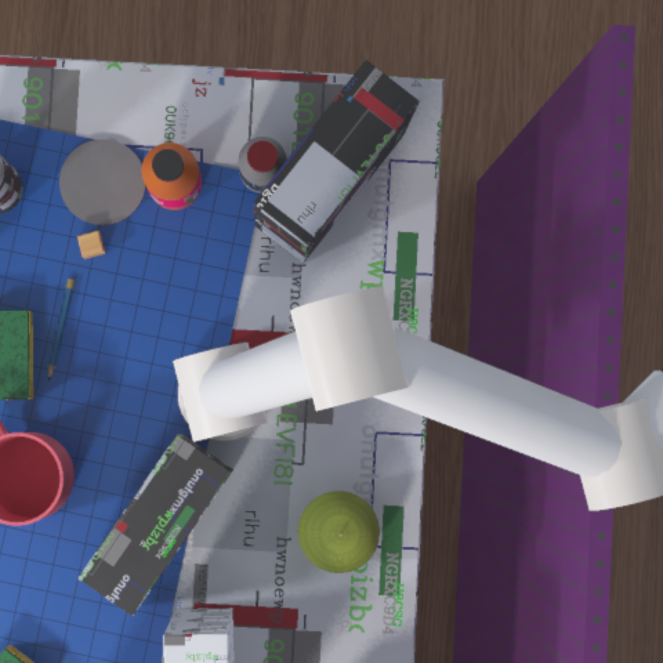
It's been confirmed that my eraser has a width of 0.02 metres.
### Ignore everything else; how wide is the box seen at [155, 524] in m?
0.06 metres.

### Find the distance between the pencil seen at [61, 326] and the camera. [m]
1.77 metres.

